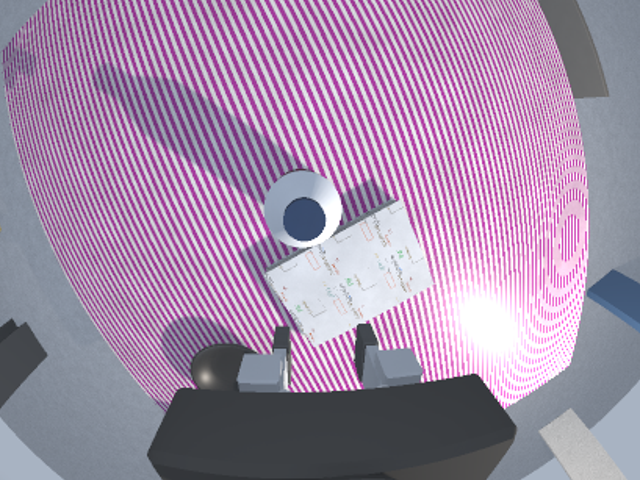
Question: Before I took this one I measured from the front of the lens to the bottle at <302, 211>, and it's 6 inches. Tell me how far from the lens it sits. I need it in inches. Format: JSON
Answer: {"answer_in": 6}

